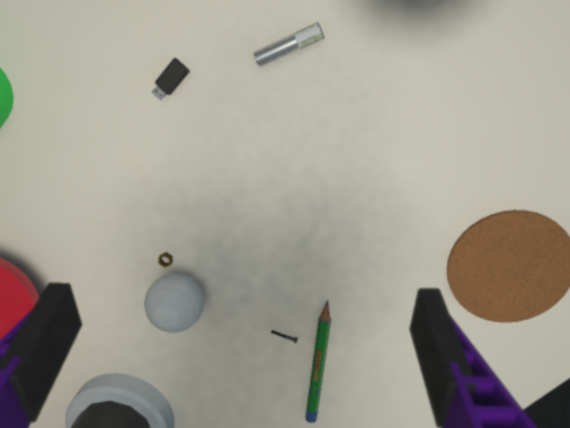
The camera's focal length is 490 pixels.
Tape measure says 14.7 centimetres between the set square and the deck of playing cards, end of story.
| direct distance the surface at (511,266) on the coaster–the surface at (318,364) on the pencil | 16 centimetres |
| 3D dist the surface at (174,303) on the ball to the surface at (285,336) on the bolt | 9.4 centimetres |
